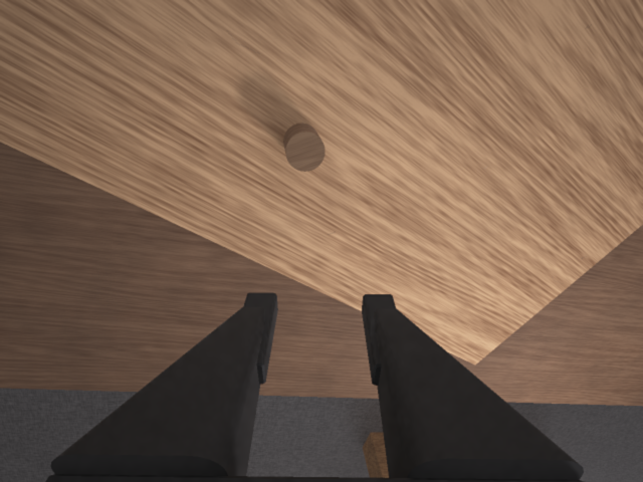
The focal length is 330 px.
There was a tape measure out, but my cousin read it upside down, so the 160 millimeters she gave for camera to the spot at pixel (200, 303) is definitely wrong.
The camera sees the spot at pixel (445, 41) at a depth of 203 millimeters.
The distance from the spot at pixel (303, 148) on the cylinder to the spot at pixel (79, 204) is 157 millimeters.
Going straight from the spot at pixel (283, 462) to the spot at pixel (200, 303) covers 2209 millimeters.
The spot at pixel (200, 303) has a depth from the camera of 279 millimeters.
